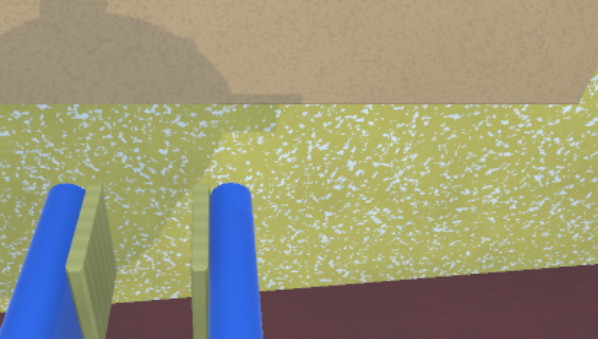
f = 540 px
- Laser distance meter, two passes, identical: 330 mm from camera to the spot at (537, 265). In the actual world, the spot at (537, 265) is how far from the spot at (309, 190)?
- The segment joining the spot at (537, 265) and the spot at (309, 190) has a length of 147 mm.
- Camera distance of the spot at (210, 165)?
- The spot at (210, 165) sits 246 mm from the camera.
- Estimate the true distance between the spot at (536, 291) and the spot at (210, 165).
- The straight-line distance between the spot at (536, 291) and the spot at (210, 165) is 288 mm.
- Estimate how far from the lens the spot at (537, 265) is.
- Along the camera's viewing axis, the spot at (537, 265) is 330 mm out.
